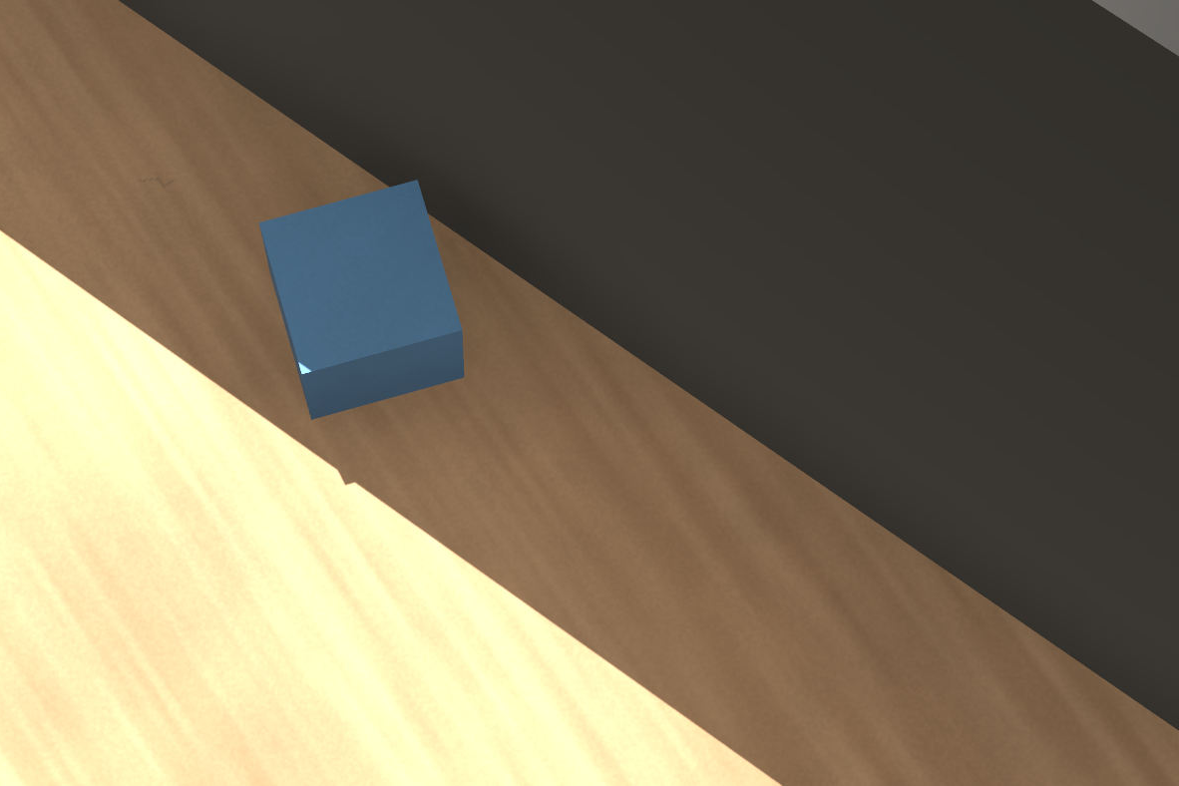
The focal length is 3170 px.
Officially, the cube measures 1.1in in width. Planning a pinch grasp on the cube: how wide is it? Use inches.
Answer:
1.1in
